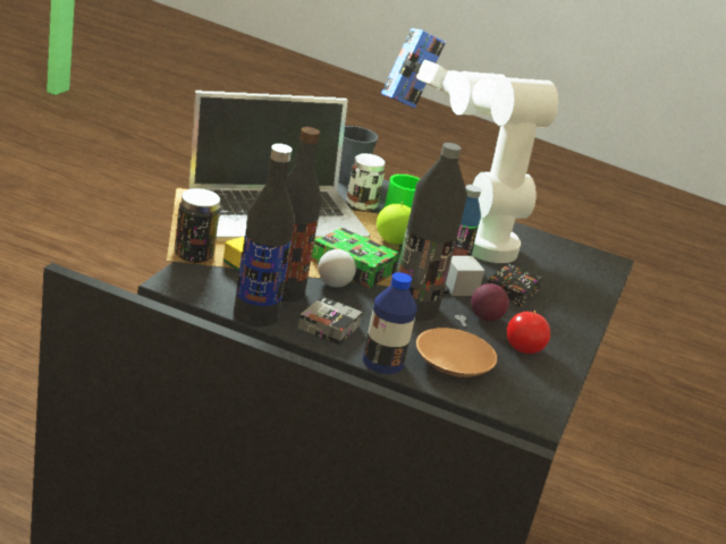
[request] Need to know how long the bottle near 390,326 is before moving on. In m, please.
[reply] 0.17 metres
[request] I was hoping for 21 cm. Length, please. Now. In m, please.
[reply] 0.17 metres
